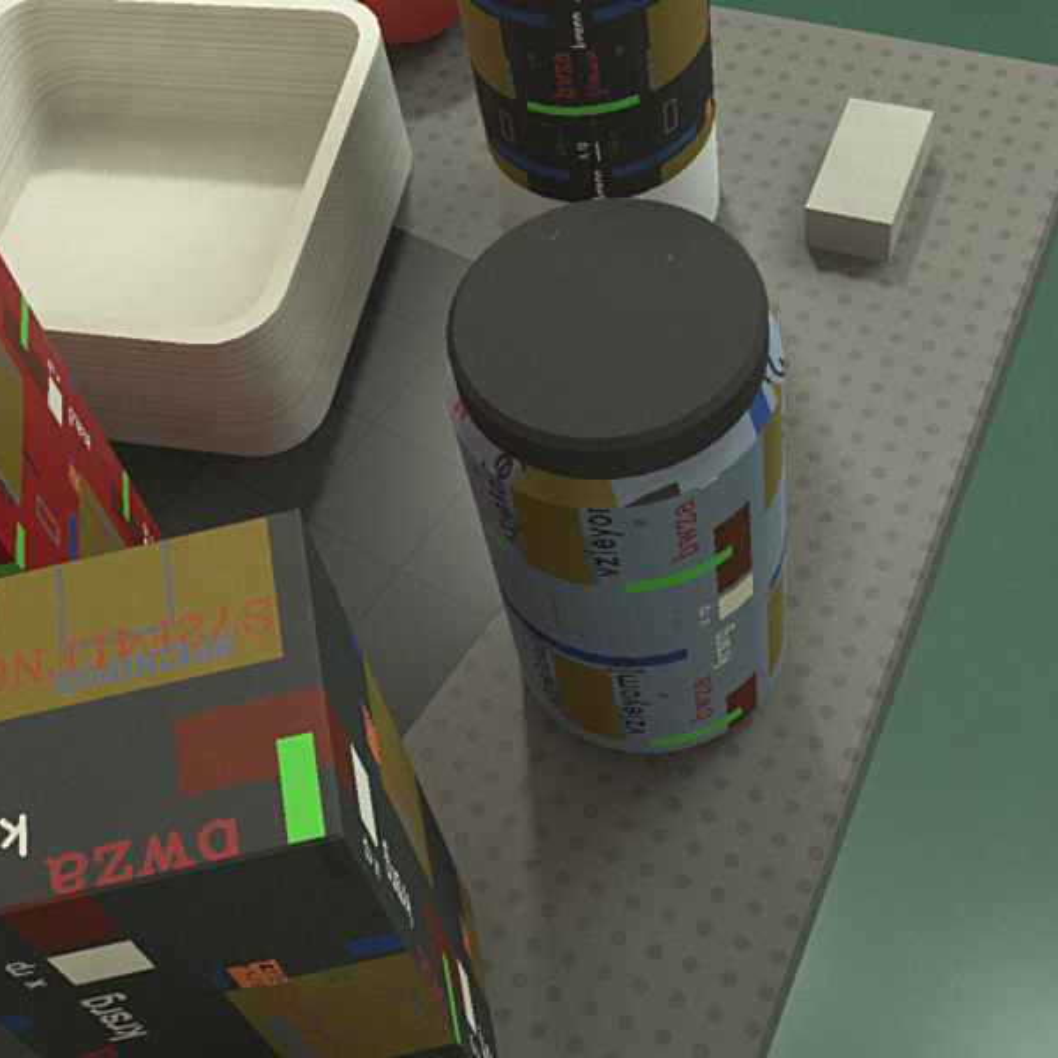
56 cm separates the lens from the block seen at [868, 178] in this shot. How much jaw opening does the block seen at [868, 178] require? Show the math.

Distance from the camera ≈ 56.0 cm (given)
Opposite edges: (824, 162), (912, 194)
Span in pixels = √((912 − 824)² + (194 − 162)²) = 94 px
Focal length ≈ 1740 px
True span = distance from the camera × span in pixels ÷ focal length = 56.0 × 94 ÷ 1740 = 3.0 cm
